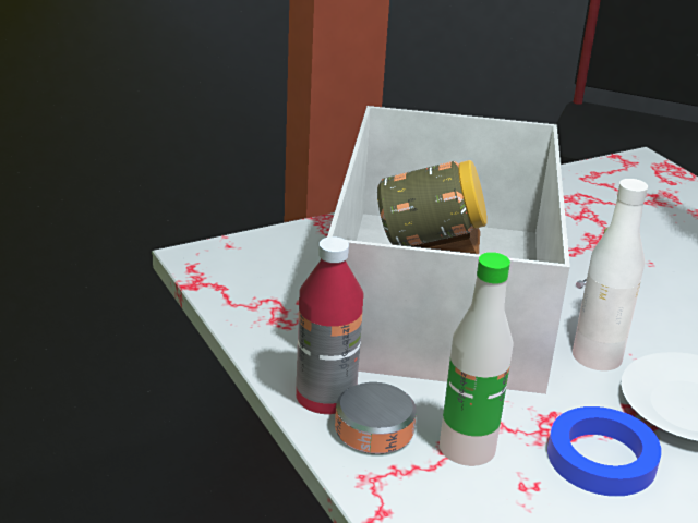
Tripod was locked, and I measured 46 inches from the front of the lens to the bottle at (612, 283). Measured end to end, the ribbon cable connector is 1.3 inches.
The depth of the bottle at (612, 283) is 46 inches.
